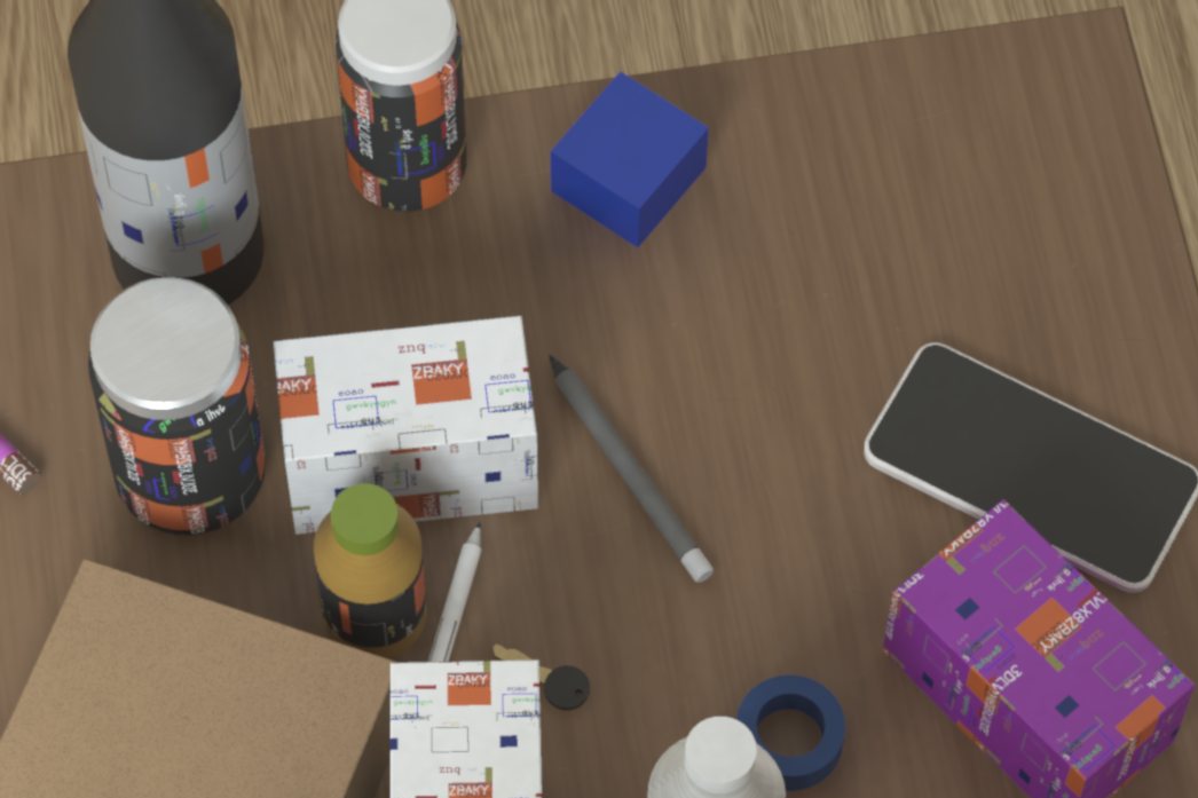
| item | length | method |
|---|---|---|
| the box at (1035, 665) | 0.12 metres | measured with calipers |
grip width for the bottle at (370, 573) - 0.04 metres
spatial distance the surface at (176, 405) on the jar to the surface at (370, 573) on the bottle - 0.1 metres
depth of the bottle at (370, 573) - 1.54 metres
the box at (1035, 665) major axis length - 0.12 metres
